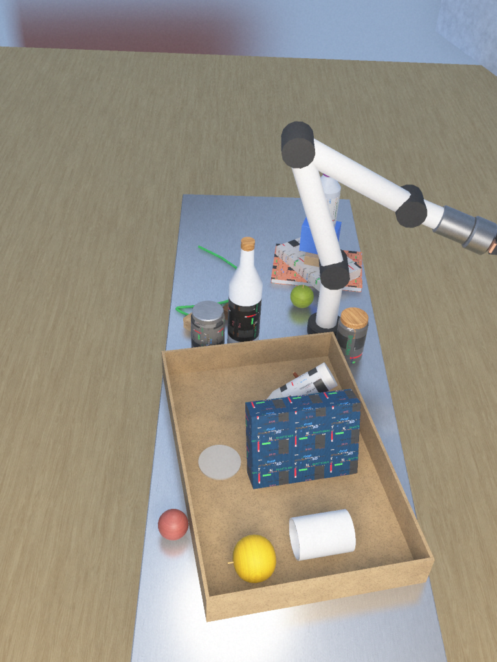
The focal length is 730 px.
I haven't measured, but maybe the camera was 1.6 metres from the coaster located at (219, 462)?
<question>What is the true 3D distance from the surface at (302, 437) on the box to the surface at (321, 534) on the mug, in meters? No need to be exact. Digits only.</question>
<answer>0.2</answer>
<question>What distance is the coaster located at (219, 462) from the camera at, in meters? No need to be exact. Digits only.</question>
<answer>1.5</answer>
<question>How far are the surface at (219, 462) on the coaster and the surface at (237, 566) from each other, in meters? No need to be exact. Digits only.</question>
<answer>0.3</answer>
